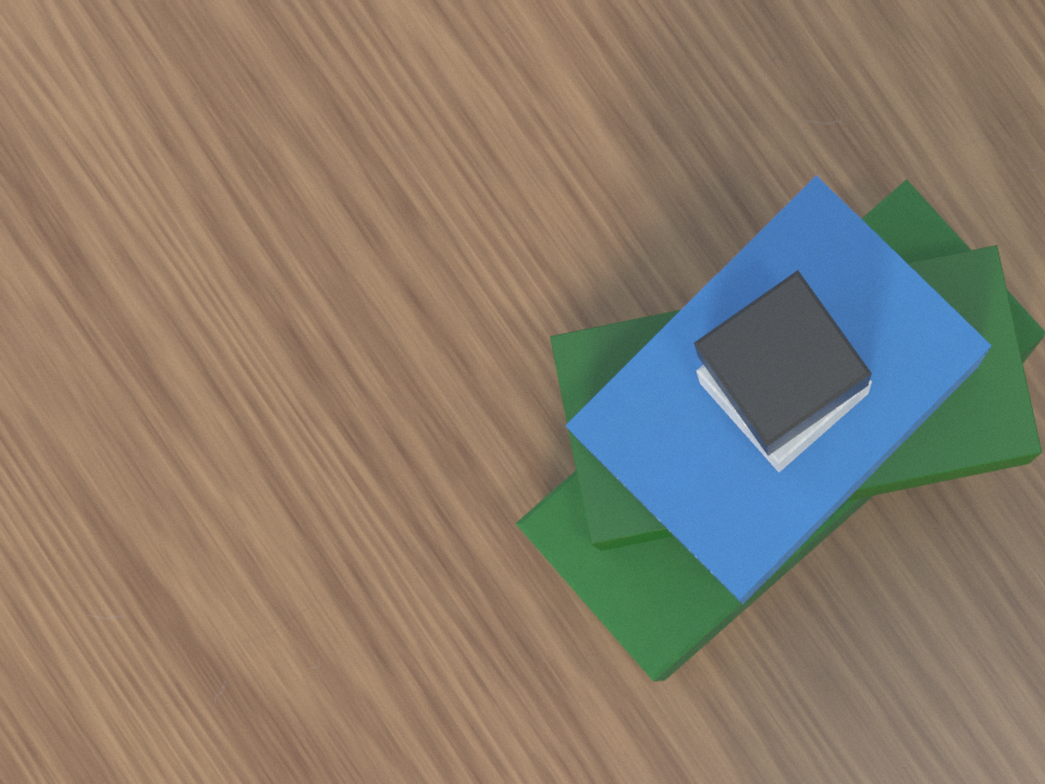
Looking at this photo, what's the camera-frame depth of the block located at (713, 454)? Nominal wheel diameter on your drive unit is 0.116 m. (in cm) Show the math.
Actual size ≈ 6.3 cm
Edges: (692, 299), (869, 476)
Apparent size = √((869 − 692)² + (476 − 299)²) = 250 px
Focal length ≈ 2680 px
Depth = focal length × actual size / apparent size = 2680 × 6.3 / 250 = 67.5 cm
